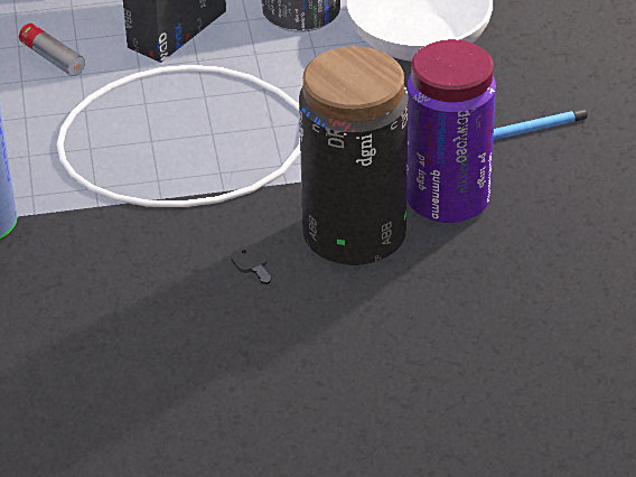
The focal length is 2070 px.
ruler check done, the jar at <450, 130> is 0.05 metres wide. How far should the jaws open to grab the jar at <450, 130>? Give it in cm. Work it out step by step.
Real size = 5.0 cm (your figure)
There's nothing to calculate: the width is 5.0 cm.
